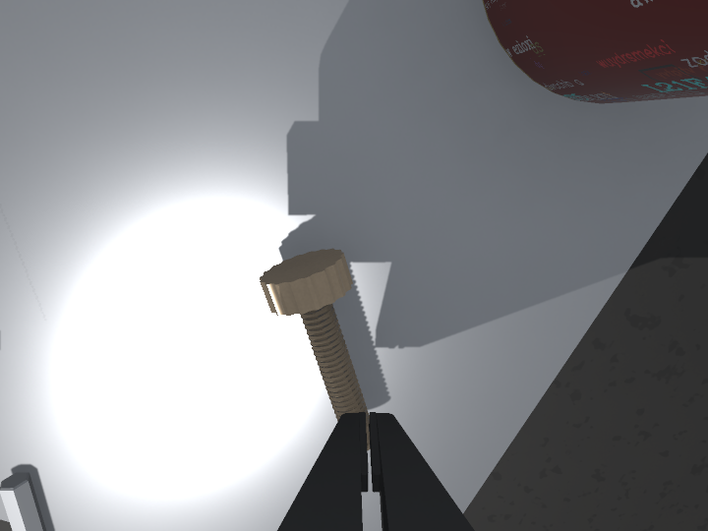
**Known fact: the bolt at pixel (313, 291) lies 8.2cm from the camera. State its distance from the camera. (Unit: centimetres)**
8.2cm

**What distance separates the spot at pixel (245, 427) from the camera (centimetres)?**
11.2cm

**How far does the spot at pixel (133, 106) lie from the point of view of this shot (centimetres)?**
8.8cm

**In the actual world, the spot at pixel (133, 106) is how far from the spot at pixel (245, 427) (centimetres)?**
8cm

